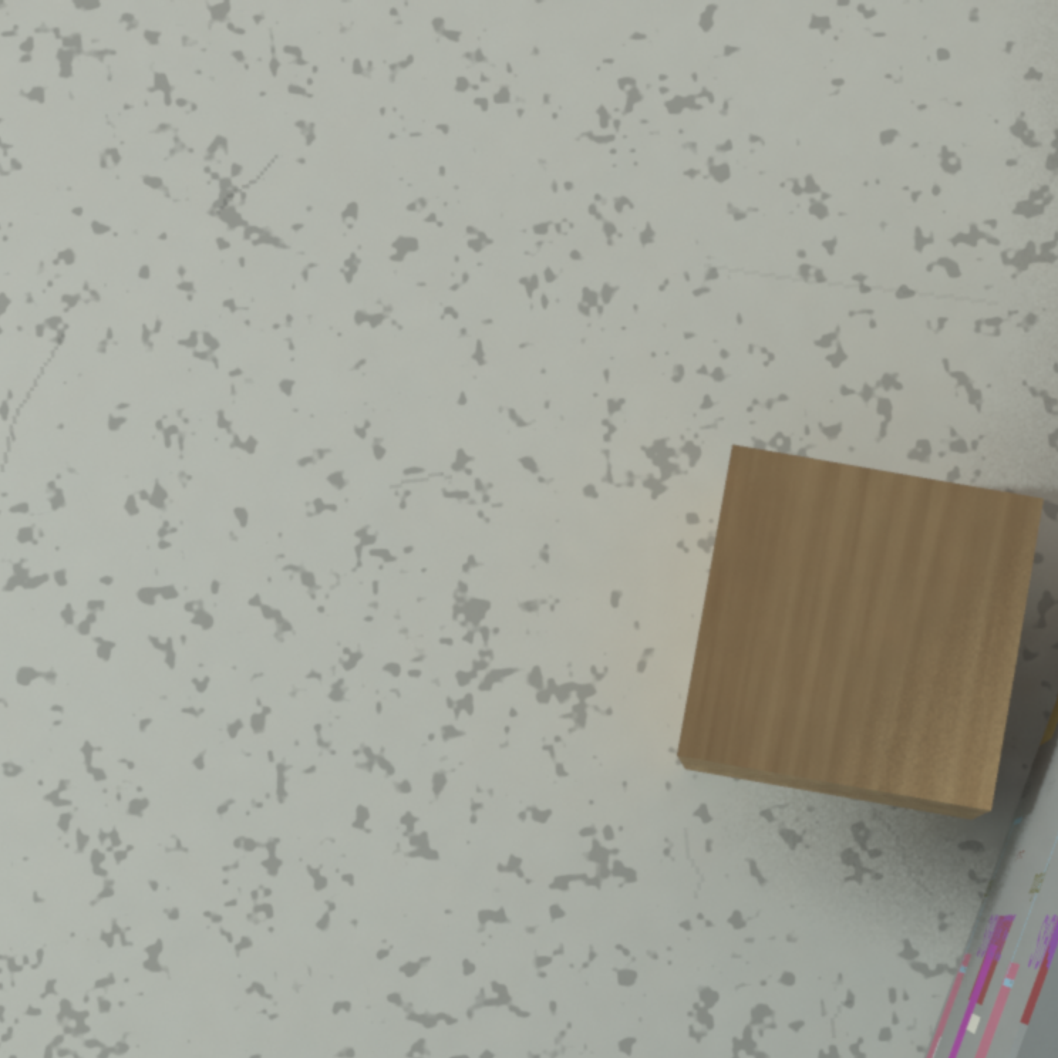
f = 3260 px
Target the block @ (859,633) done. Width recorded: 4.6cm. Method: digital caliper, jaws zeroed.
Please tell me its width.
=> 4.6cm
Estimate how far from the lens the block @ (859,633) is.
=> 47.3cm
